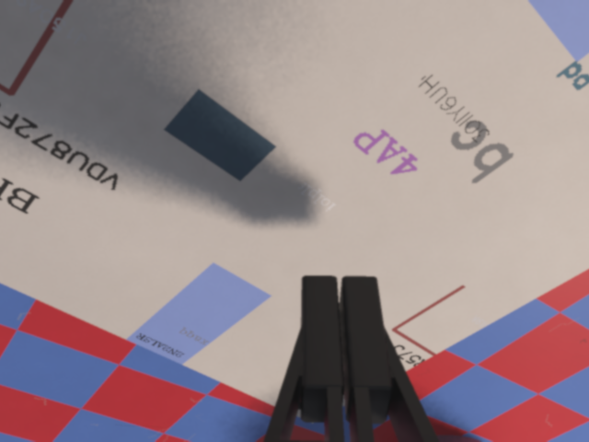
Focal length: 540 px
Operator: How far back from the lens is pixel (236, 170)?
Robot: around 132 mm
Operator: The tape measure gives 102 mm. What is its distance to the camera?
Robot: 102 mm
